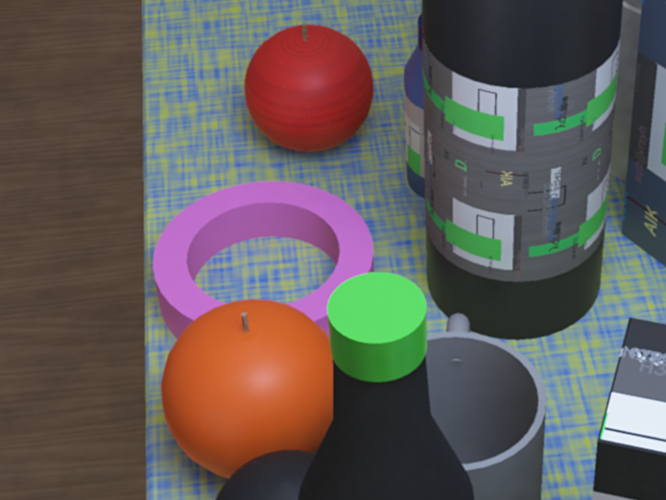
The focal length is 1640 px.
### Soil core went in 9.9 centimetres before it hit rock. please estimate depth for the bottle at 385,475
about 52.5 centimetres

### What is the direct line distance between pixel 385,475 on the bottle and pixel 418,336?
about 5.6 centimetres

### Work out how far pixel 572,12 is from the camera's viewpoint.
about 67.1 centimetres

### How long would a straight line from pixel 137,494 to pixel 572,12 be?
about 96.6 centimetres

